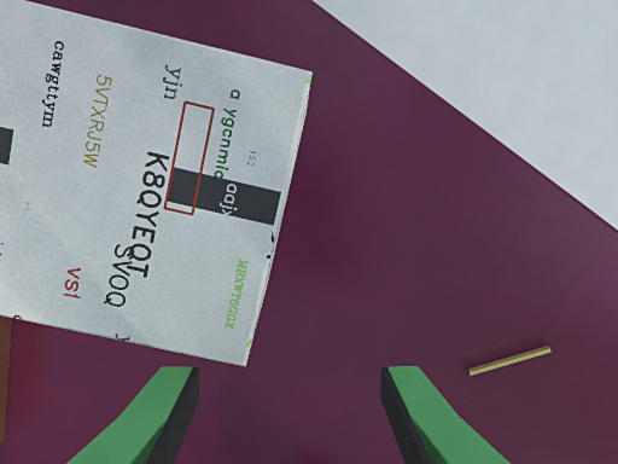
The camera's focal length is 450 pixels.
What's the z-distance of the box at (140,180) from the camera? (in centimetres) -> Roughly 10.1 cm.
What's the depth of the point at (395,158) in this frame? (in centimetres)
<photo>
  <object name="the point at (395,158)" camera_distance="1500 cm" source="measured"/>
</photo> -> About 17.9 cm, going by the photo. Is 1500 cm a typo?
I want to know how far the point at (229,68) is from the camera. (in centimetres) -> Roughly 9.8 cm.
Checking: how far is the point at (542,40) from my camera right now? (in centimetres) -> Roughly 104.5 cm.
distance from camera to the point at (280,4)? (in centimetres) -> Roughly 17 cm.
